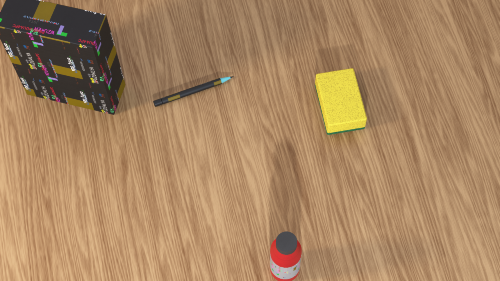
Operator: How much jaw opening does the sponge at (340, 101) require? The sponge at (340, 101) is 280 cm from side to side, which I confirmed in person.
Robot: I think there's been a mix-up: it looks like 7 cm, not 280 cm.
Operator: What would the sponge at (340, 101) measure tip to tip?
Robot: around 10 cm
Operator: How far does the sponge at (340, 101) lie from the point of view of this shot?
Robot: around 142 cm
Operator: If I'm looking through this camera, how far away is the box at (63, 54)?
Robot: around 131 cm
